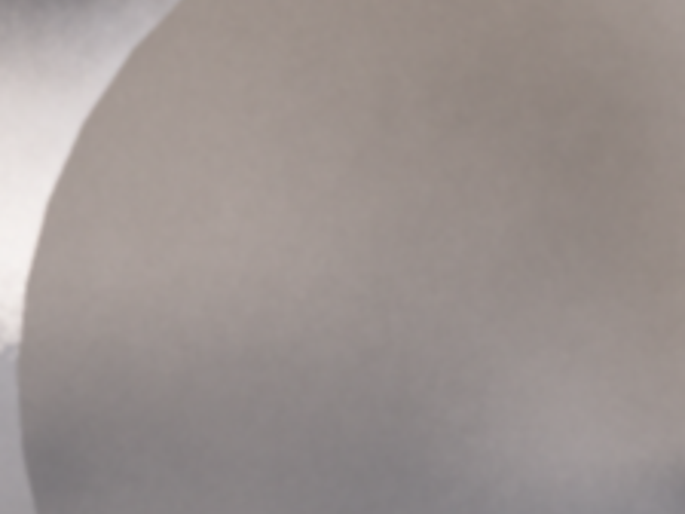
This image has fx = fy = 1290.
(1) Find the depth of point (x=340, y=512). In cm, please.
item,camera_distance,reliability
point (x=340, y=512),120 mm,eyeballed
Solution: Roughly 11.4 cm.
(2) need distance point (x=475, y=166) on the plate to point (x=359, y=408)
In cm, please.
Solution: Around 2.3 cm.
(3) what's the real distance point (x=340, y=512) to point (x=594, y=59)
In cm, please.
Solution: Around 4.5 cm.
